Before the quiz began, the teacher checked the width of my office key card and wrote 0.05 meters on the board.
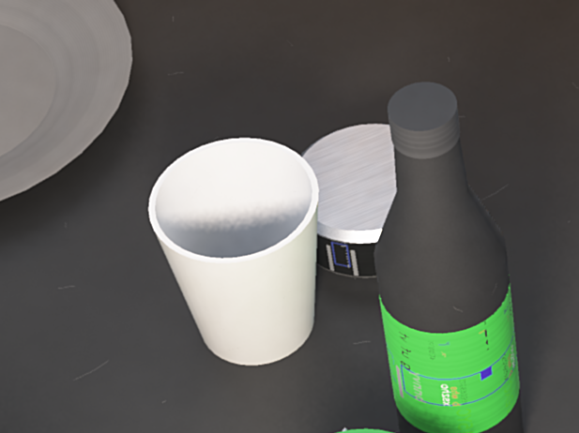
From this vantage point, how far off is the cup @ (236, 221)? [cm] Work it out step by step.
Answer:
Physical size ≈ 7.6 cm
Edge pixels: (178, 280), (316, 218)
Size in pixels = √((316 - 178)² + (280 - 218)²) = 151 px
Focal length ≈ 2860 px
Depth = focal length · physical size / size in pixels = 2860 · 7.6 / 151 = 143.9 cm
